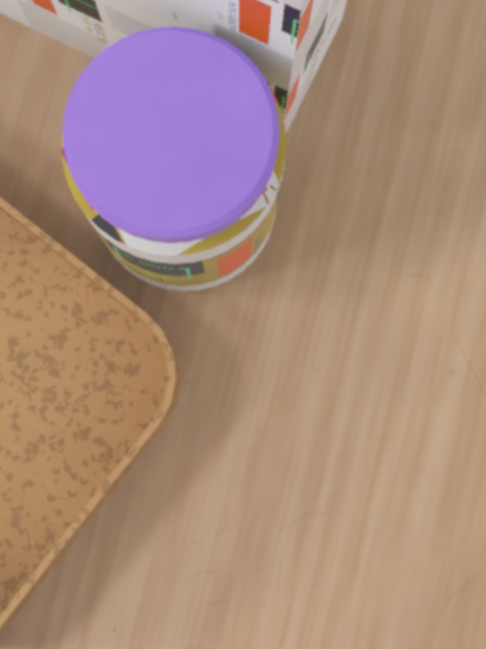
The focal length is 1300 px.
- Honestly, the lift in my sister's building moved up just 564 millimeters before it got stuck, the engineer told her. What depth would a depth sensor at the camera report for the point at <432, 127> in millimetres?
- 526 millimetres
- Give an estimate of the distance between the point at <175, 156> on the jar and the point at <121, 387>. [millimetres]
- 146 millimetres
